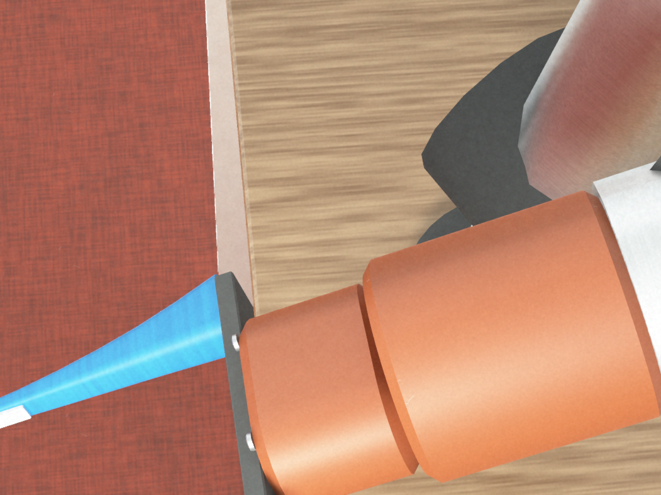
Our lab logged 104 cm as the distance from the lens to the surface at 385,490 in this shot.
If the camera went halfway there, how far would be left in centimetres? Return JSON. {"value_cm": 52}
